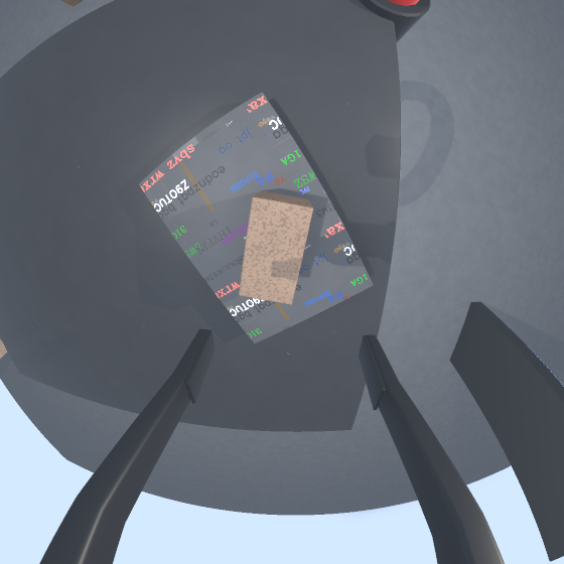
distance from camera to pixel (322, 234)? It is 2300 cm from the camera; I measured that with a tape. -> Roughly 24.4 cm. The 2300 cm figure must have the wrong number or unit.
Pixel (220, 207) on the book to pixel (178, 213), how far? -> 4.4 cm.
